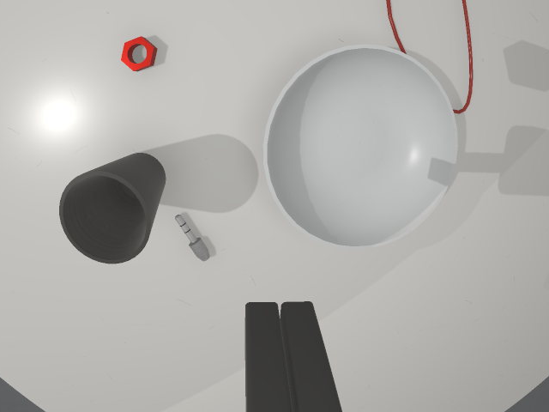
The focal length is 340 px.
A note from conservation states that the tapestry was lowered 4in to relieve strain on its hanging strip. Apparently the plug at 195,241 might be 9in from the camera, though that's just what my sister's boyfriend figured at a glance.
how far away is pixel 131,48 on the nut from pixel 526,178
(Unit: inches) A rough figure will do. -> 17
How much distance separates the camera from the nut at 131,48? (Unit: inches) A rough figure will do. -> 10
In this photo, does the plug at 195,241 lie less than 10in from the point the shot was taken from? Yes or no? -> no
